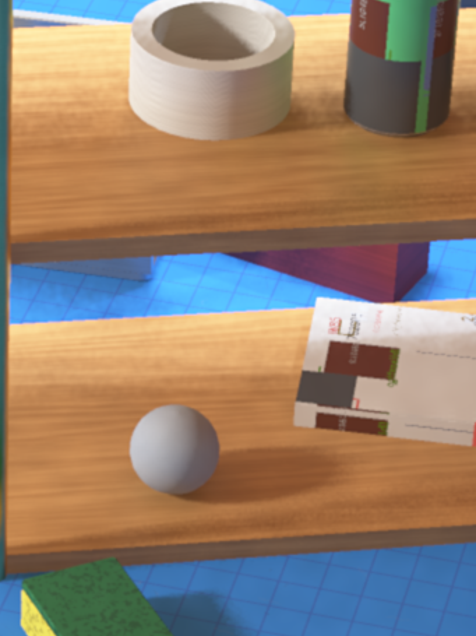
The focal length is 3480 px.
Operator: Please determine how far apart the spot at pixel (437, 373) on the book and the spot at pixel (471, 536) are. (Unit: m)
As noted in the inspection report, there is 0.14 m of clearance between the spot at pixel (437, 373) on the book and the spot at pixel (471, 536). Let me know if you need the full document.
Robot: 0.14 m.
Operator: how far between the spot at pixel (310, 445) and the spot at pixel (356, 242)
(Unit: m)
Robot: About 0.23 m.
